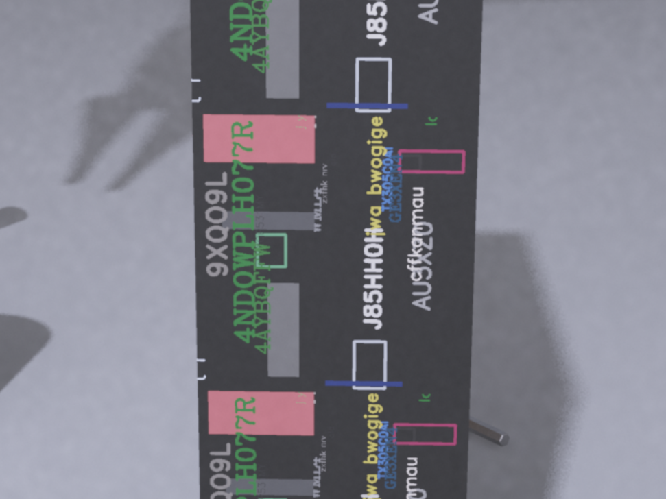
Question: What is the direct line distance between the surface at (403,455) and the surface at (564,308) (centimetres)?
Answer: 46.3

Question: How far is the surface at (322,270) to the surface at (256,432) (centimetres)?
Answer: 3.7

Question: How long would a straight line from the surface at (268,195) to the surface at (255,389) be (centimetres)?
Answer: 4.1

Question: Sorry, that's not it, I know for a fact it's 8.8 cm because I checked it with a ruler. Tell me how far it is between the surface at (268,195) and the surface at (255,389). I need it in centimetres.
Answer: 8.8

